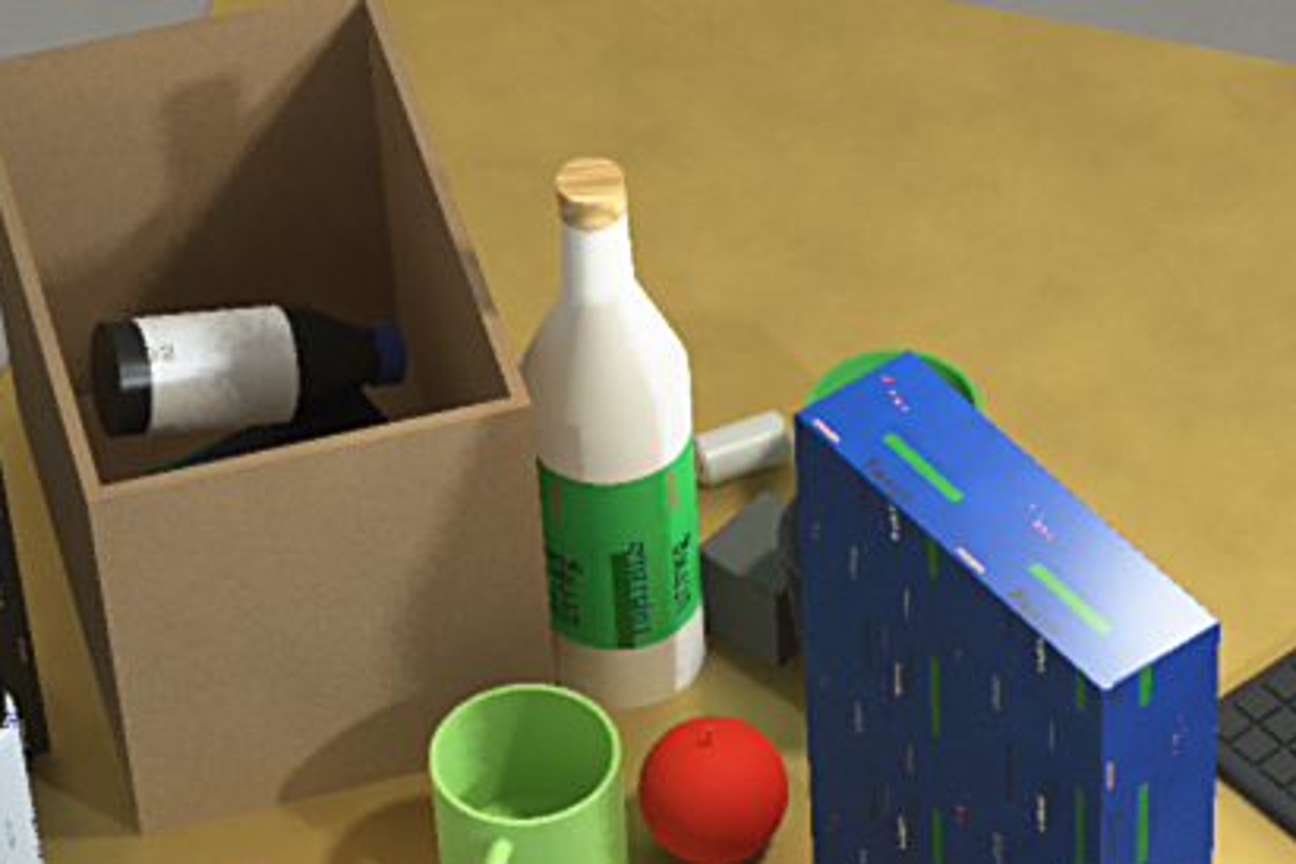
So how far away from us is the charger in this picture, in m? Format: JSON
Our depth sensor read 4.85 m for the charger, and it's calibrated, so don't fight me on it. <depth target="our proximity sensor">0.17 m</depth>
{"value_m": 4.85}
